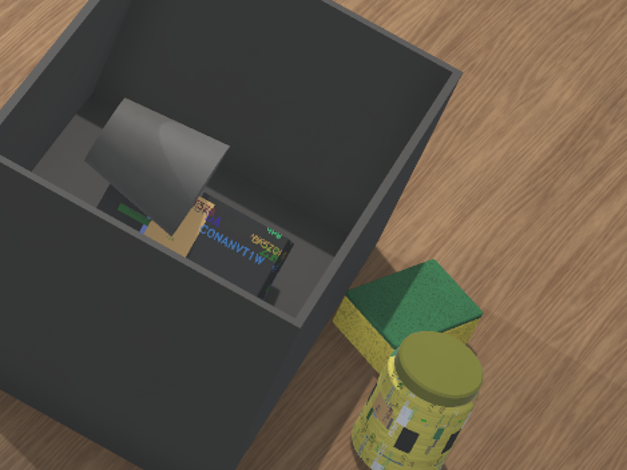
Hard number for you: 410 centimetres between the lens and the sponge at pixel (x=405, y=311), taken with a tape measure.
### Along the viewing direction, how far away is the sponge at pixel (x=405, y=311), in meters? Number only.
4.1

